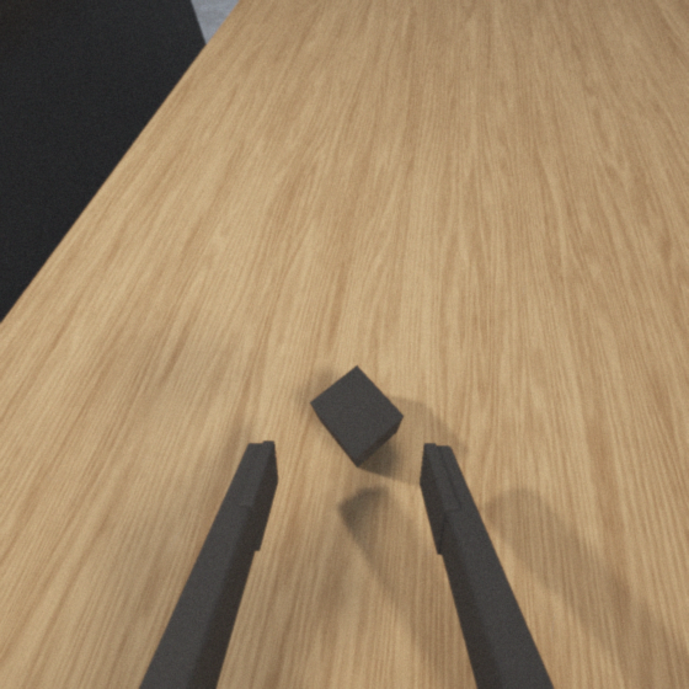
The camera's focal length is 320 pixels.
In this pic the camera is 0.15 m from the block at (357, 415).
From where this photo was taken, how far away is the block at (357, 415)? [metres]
0.15 m

